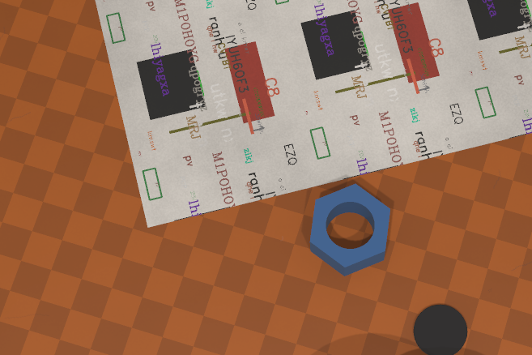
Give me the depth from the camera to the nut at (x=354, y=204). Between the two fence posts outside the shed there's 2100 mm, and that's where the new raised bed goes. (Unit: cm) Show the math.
Physical size ~ 3.2 cm
Opposite edges: (311, 225), (386, 234)
Apparent size = sqrt((386 - 311)**2 + (234 - 225)**2) = 76 px
Focal length ~ 1370 px
Depth = focal length * physical size / apparent size = 1370 * 3.2 / 76 = 57.7 cm
